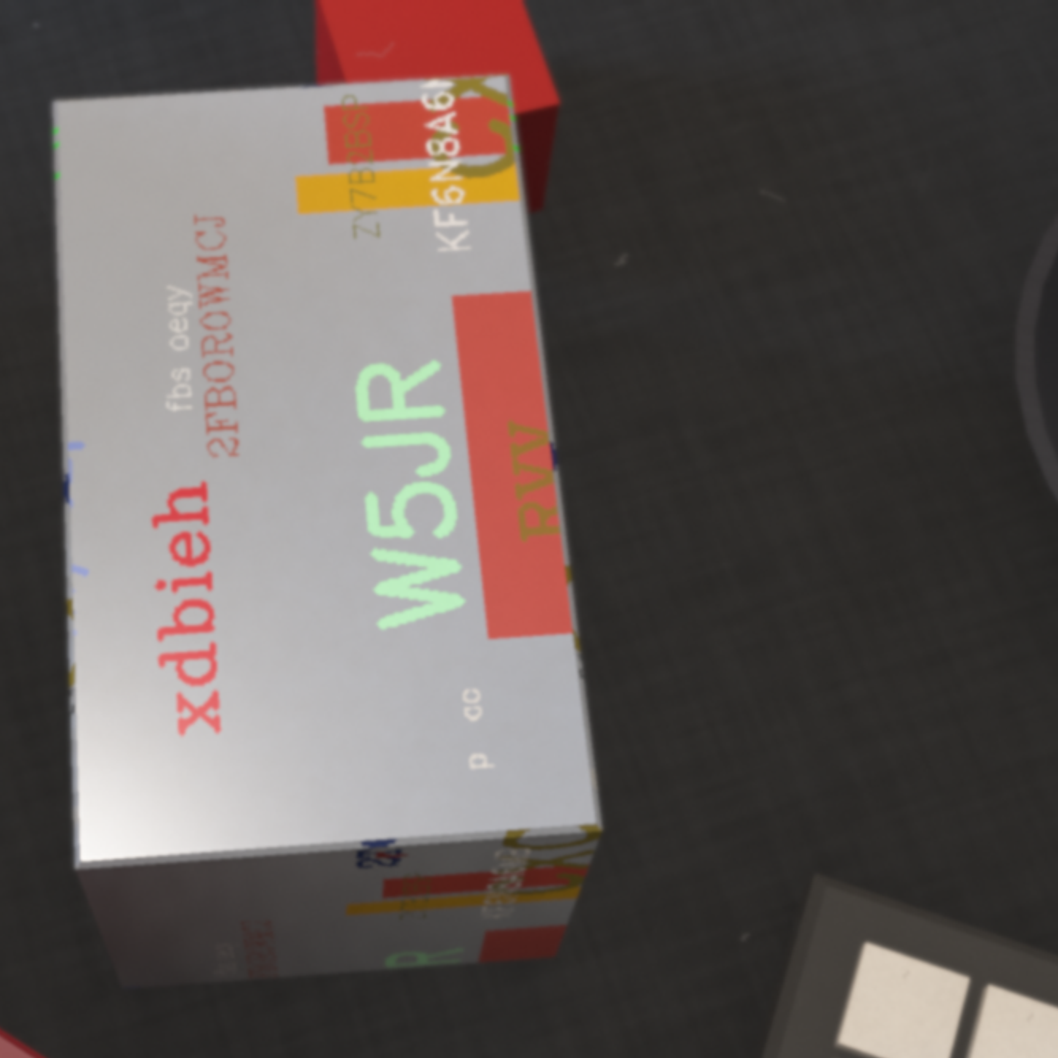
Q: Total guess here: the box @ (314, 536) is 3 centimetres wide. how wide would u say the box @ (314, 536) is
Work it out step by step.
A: Depth ≈ 30.9 cm
Endpoints: (67, 546), (562, 517)
Apparent size = √((562 - 67)² + (546 - 517)²) = 496 px
Focal length ≈ 2270 px
True size = depth × apparent size / focal length = 30.9 × 496 / 2270 = 6.8 cm
